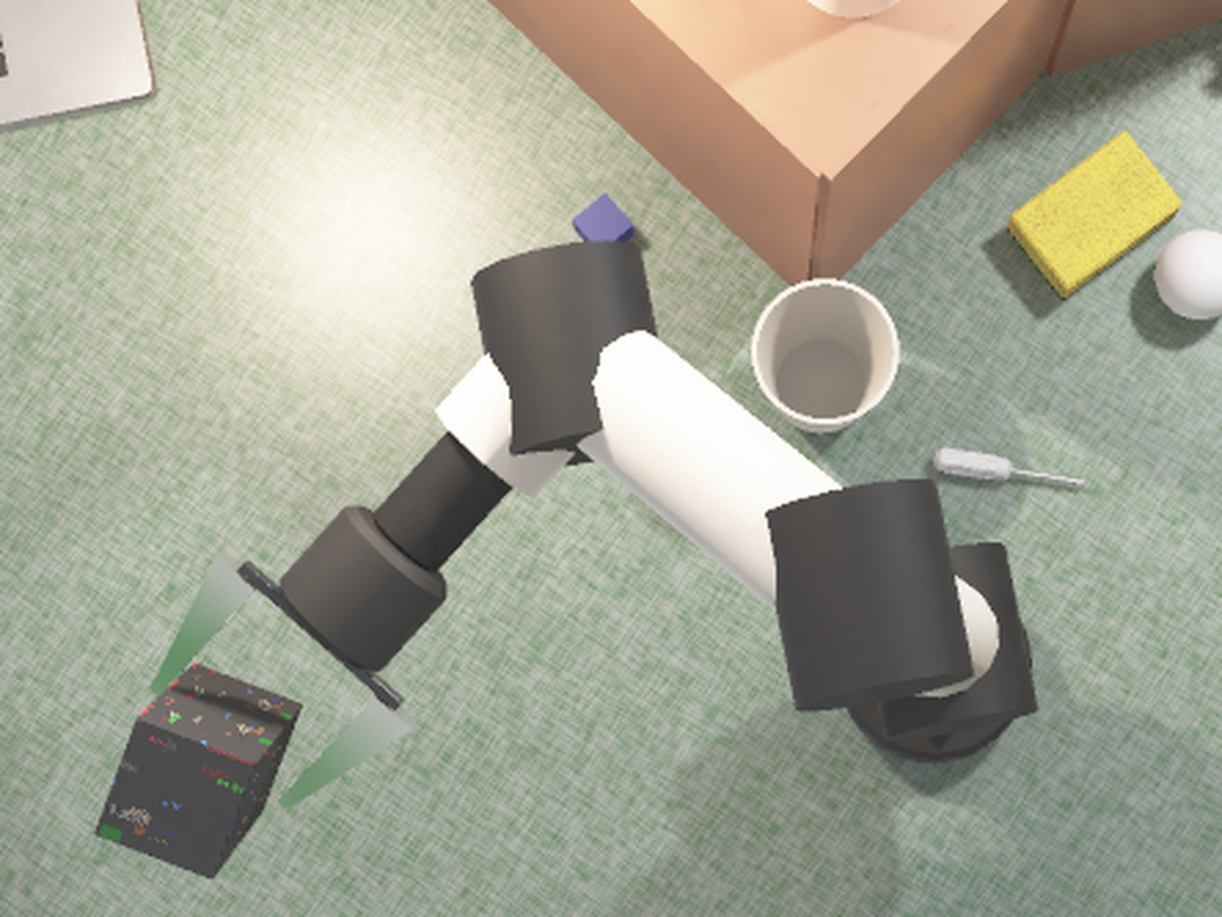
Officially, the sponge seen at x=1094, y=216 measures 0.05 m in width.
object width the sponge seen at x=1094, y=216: 0.05 m
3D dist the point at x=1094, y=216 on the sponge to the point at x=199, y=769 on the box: 0.59 m
